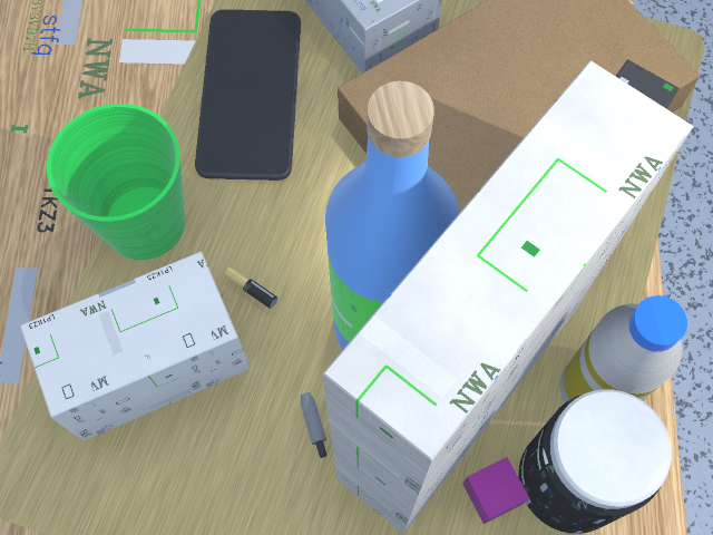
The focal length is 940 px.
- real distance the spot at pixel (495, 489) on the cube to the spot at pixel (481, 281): 25 centimetres.
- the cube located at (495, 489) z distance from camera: 63 centimetres.
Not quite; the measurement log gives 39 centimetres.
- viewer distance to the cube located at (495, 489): 39 centimetres.
